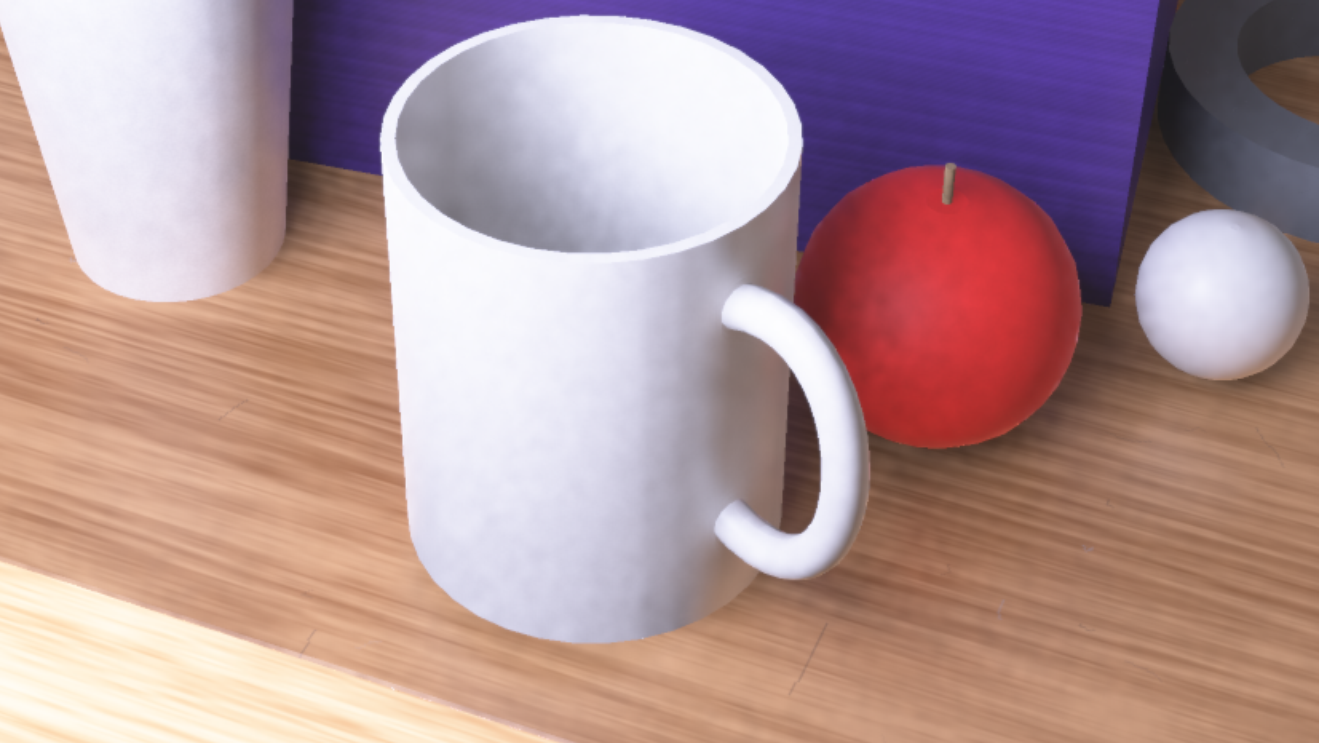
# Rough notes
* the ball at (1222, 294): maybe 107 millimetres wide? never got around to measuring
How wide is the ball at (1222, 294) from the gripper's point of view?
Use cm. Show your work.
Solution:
Distance from the camera ≈ 62.6 cm
Opposite edges: (1136, 294), (1308, 294)
Size in the image = 1308 − 1136 = 172 px
Focal length ≈ 2540 px
Actual size = distance from the camera × size in the image / focal length = 62.6 × 172 / 2540 = 4.2 cm
